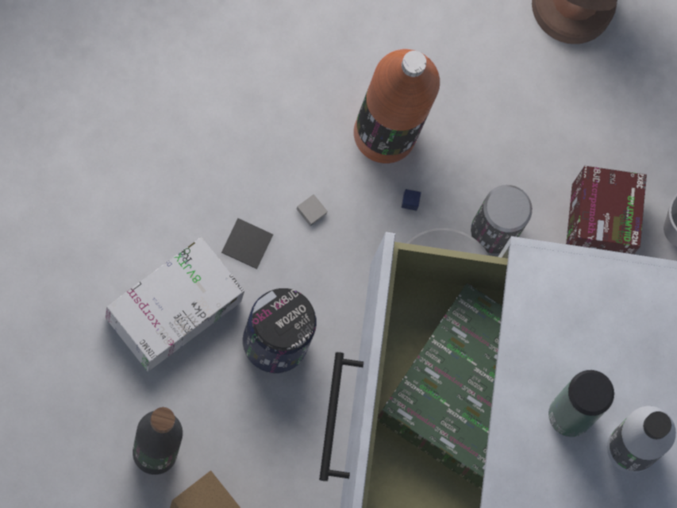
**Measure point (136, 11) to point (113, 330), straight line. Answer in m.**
0.45 m.

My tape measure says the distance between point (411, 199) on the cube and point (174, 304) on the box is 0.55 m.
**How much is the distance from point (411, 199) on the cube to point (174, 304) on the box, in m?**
0.55 m.

